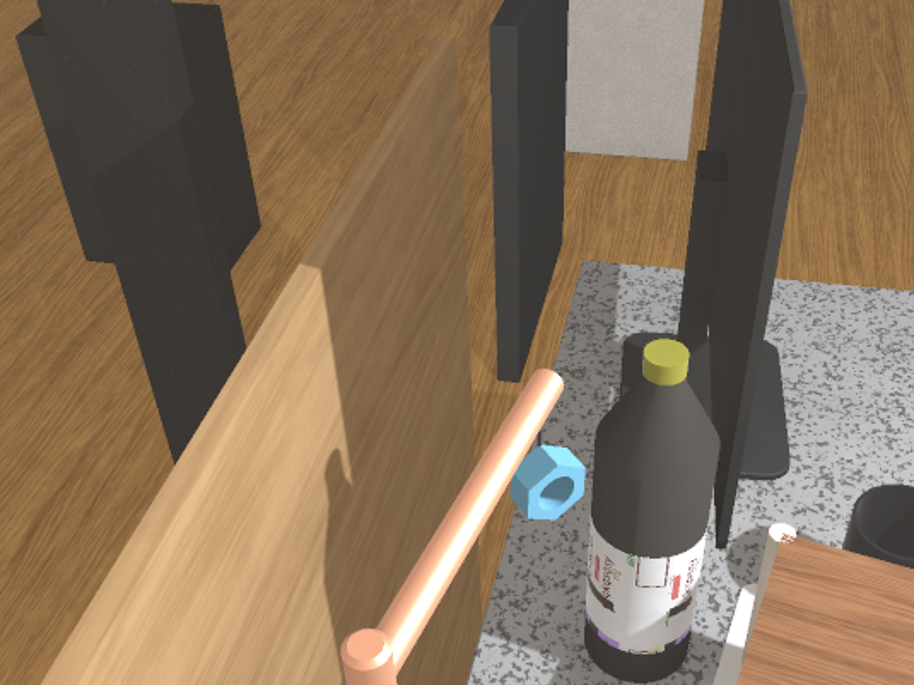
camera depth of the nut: 41 centimetres
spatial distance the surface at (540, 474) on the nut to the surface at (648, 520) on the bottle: 38 centimetres
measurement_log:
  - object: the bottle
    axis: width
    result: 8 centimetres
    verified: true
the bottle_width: 8 centimetres
